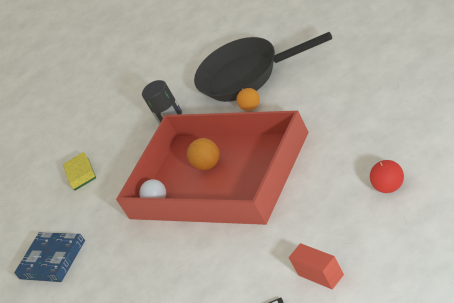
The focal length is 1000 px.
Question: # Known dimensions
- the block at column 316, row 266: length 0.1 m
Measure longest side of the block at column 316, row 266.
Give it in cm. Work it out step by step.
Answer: Actual span ≈ 10.0 cm (as stated)
No estimate is needed, so the answer is 10.0 cm.
